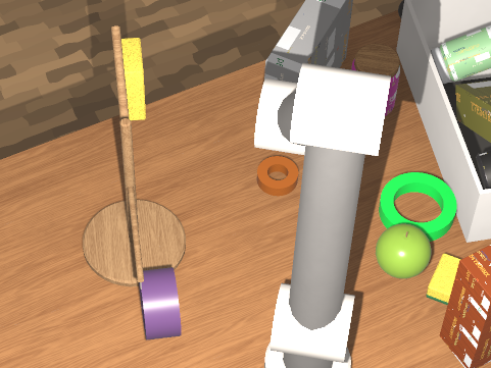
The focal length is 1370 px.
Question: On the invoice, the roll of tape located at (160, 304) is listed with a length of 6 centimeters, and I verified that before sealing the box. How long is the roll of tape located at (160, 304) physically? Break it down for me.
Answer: Actual span ≈ 6.0 cm (given)
Answer: 6.0 cm
